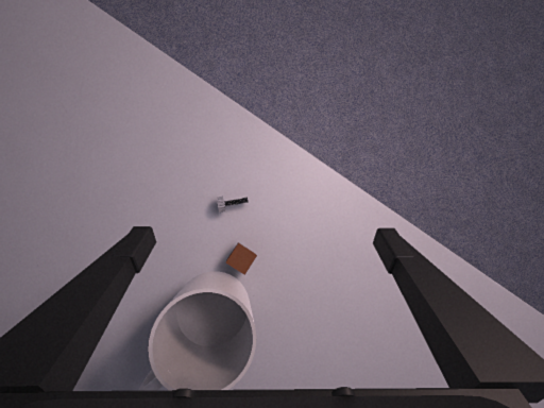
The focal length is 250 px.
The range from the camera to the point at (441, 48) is 126.6 cm.
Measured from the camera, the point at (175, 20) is 106.7 cm away.
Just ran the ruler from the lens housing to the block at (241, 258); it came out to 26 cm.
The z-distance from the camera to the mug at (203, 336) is 26.5 cm.
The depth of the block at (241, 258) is 26 cm.
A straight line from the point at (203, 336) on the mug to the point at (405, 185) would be 107.6 cm long.
